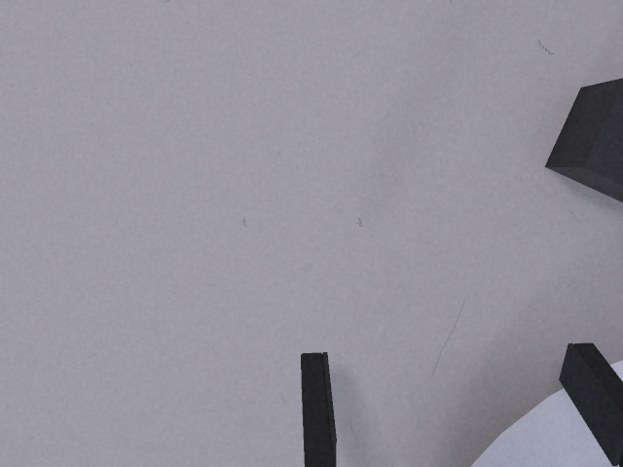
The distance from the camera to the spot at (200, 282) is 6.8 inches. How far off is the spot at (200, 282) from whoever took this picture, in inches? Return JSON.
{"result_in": 6.8}
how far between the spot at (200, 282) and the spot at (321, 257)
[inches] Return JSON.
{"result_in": 1.5}
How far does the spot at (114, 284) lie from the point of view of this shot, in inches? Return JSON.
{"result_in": 6.7}
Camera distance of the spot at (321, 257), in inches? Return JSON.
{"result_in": 6.9}
